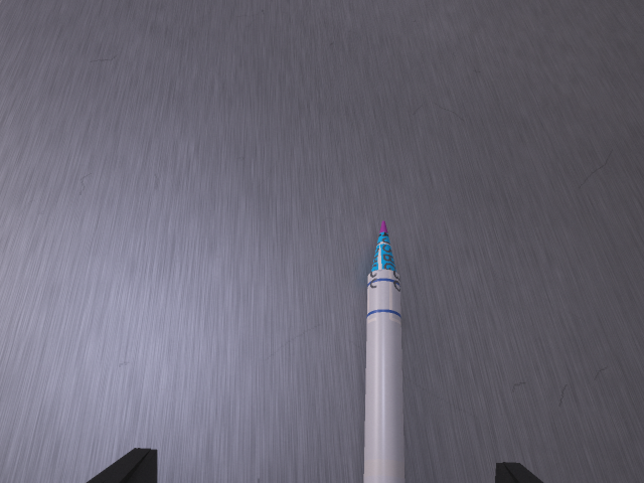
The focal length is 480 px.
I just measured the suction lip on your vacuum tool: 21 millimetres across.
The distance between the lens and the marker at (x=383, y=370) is 154 millimetres.
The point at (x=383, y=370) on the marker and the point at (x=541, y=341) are 70 millimetres apart.
